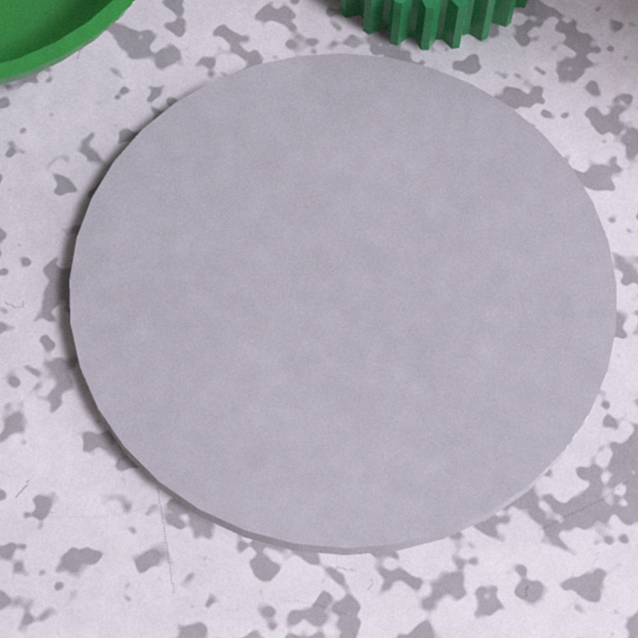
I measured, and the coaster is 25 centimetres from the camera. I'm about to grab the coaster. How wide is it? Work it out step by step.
Depth ≈ 25.0 cm (given)
Edge pixels: (70, 304), (616, 304)
Size in pixels = 616 − 70 = 546 px
Focal length ≈ 1610 px
Physical size = depth × size in pixels / focal length = 25.0 × 546 / 1610 = 8.5 cm
